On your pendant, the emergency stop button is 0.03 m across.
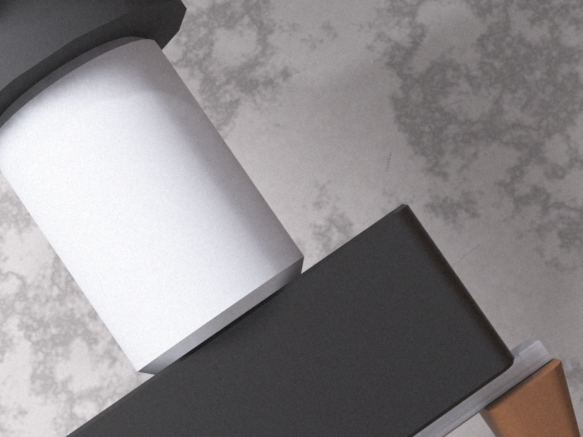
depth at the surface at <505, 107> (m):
0.45
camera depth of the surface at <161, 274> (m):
0.27
